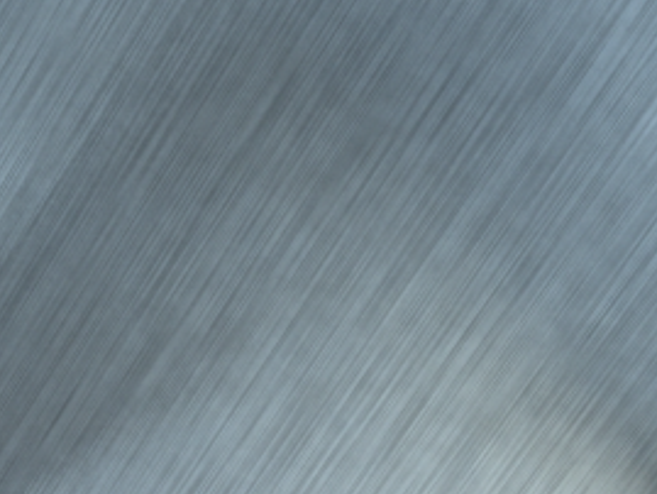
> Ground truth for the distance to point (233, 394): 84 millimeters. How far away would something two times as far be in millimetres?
168 millimeters.
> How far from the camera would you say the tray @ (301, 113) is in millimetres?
~77 millimeters.
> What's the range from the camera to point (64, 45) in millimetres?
~75 millimeters.
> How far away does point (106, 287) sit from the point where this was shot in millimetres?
~81 millimeters.
